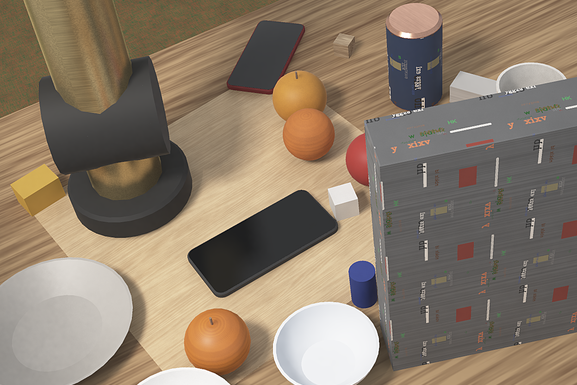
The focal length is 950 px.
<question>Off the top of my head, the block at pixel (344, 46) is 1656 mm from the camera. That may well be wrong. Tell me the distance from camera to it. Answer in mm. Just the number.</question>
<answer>1251</answer>
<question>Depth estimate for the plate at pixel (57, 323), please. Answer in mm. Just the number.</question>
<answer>1015</answer>
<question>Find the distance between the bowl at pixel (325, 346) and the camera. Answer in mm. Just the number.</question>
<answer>956</answer>
